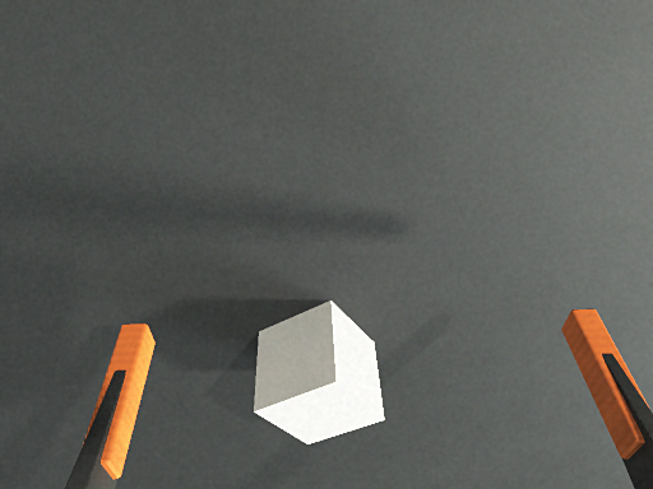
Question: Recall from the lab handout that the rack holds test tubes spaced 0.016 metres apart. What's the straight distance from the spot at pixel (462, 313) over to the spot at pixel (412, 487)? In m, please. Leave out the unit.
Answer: 0.156

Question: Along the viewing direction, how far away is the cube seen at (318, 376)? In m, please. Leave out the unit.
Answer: 0.139

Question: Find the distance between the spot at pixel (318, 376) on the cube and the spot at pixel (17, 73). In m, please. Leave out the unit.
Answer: 0.102

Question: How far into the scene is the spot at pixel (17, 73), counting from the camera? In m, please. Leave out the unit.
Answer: 0.099

